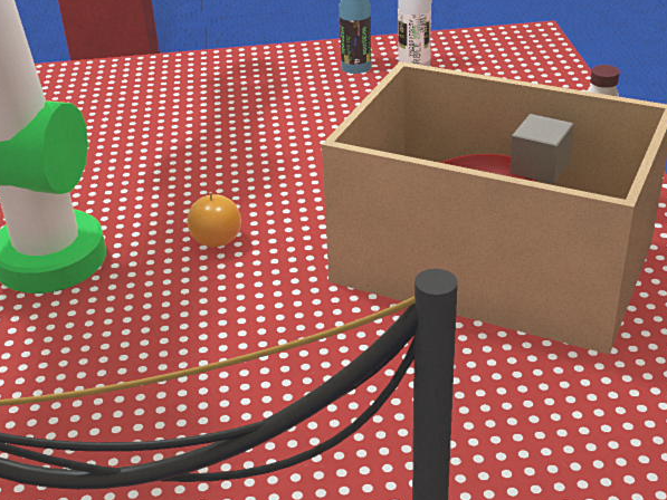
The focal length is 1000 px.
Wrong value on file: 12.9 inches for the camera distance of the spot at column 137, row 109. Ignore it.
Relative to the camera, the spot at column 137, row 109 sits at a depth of 56 inches.
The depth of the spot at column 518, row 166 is 40.6 inches.
